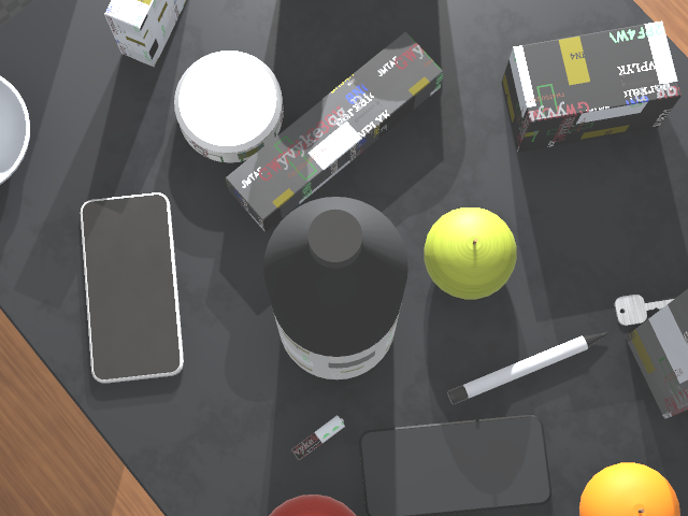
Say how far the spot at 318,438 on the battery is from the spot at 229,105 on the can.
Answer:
Approximately 26.8 cm
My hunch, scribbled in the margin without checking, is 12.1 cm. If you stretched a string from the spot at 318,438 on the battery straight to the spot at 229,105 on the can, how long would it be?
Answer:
Approximately 26.8 cm
